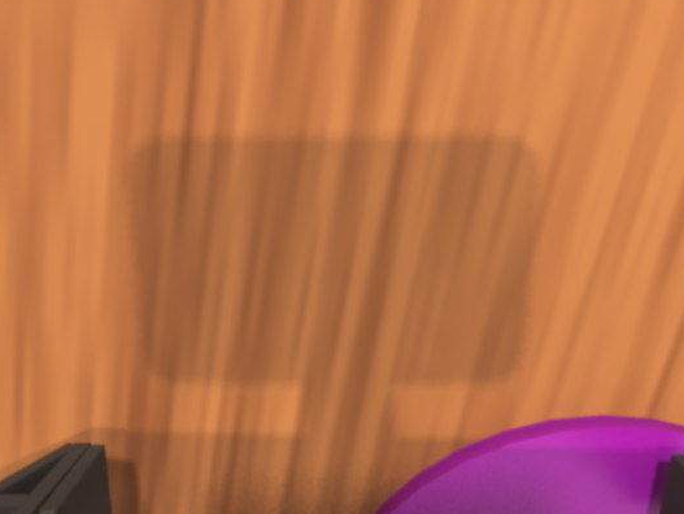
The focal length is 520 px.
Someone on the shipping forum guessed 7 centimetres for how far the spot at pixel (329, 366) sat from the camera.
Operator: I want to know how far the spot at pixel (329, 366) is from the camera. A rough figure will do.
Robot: Approximately 9 centimetres.
